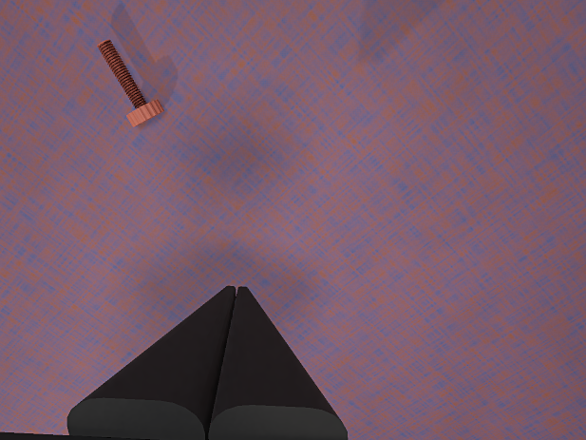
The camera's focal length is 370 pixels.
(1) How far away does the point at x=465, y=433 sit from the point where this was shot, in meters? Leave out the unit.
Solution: 0.234
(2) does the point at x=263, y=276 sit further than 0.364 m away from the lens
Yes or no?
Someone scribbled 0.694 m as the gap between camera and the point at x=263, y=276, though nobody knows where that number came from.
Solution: no
